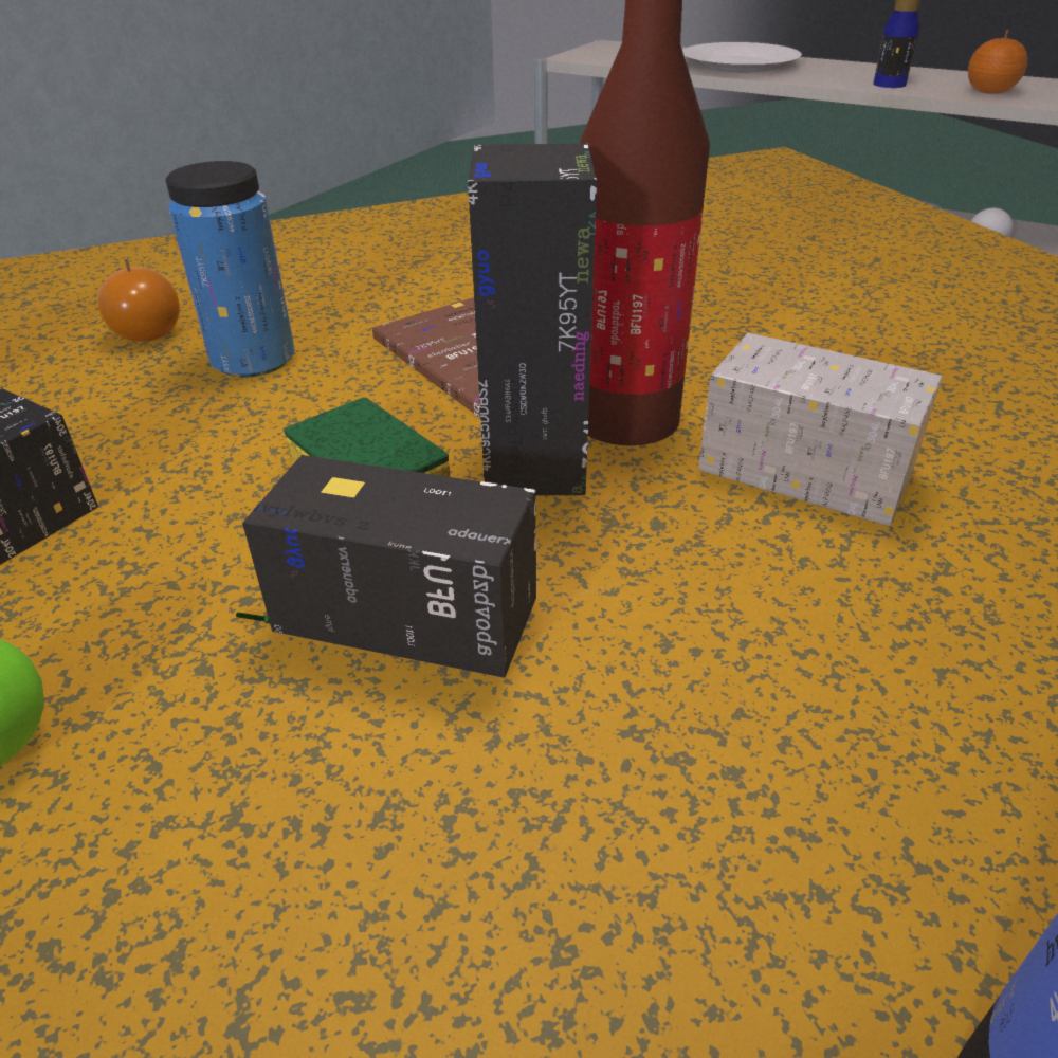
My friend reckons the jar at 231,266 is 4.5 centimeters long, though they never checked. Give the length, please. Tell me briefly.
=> The span of the jar at 231,266 along its longest direction is 15.2 centimeters.
